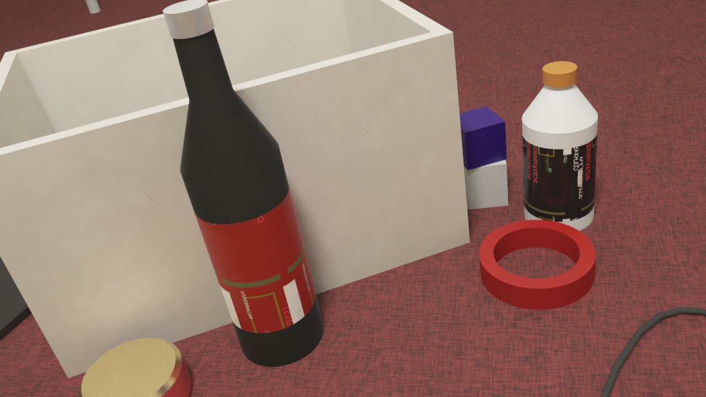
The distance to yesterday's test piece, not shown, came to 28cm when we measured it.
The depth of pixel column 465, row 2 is 133.8cm.
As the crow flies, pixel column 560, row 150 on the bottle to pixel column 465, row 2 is 81.6cm.
